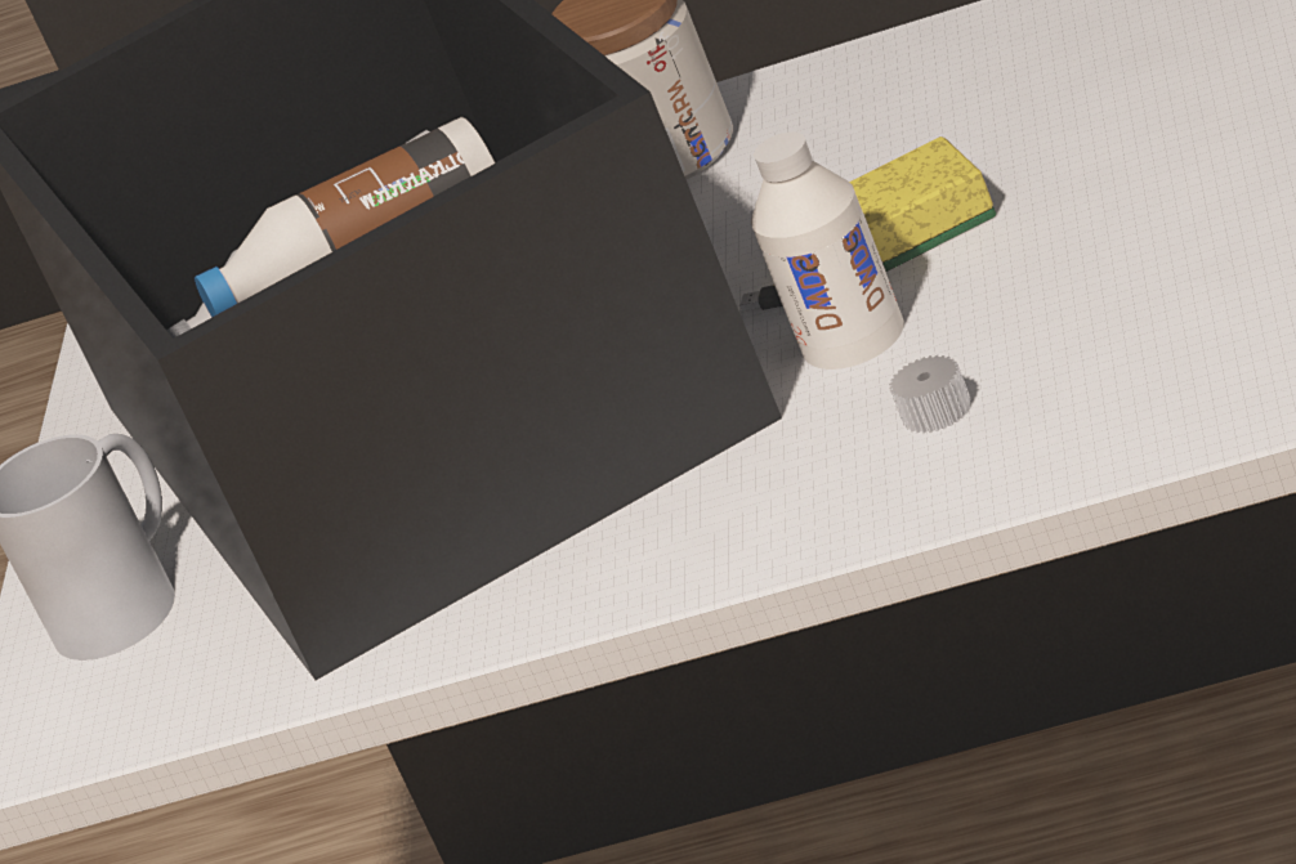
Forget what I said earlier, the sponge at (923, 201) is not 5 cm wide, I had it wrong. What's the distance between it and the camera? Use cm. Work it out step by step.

Actual size ≈ 7.2 cm
Edge pixels: (869, 226), (979, 170)
Apparent size = √((979 - 869)² + (226 - 170)²) = 123 px
Focal length ≈ 4170 px
Depth = focal length · actual size / apparent size = 4170 · 7.2 / 123 = 244.1 cm
